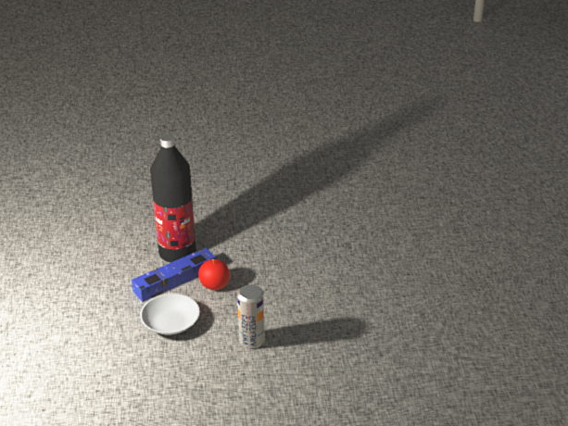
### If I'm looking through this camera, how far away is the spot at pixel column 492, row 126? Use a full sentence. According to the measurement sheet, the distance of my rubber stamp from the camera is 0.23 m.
The depth of the spot at pixel column 492, row 126 is 2.76 m.

